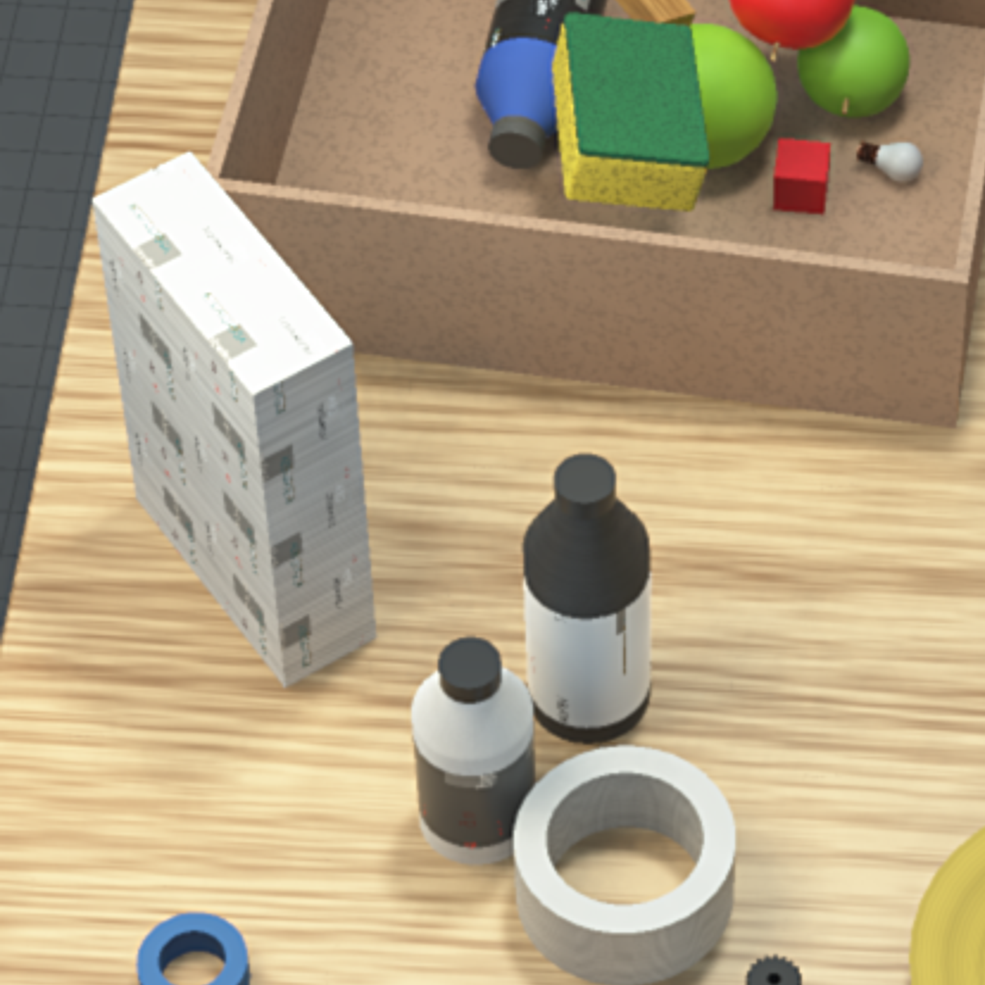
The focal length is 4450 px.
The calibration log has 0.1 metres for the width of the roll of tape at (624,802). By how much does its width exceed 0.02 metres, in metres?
0.08 metres.
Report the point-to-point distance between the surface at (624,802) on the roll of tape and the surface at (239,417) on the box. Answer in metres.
Approximately 0.26 metres.
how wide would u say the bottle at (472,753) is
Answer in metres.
Approximately 0.05 metres.
